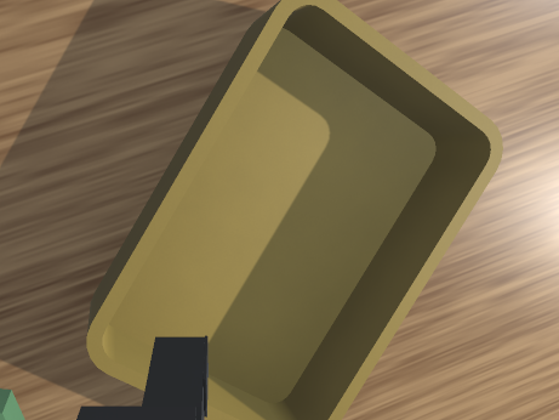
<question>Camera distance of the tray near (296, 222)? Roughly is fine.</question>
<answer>9 in.</answer>
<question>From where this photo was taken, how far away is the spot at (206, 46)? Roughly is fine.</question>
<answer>8 in.</answer>
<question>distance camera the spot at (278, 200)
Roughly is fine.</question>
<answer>9 in.</answer>
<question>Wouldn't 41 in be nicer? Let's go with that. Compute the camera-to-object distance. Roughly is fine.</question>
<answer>9 in.</answer>
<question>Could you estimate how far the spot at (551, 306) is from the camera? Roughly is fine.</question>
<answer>12 in.</answer>
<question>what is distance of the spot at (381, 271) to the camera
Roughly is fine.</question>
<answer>10 in.</answer>
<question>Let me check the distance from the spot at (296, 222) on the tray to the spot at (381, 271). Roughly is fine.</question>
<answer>2 in.</answer>
